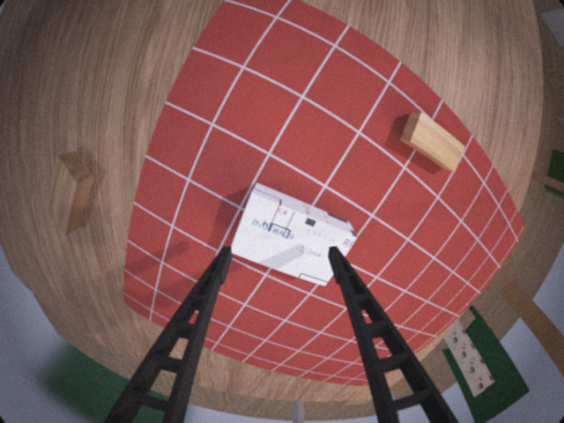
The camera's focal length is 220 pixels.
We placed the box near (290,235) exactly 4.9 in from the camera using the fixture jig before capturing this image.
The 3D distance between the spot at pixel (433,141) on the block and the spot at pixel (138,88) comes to 7.9 in.
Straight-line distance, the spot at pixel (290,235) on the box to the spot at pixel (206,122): 3.4 in.
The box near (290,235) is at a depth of 4.9 in.
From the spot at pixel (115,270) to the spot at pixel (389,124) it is 10.8 in.
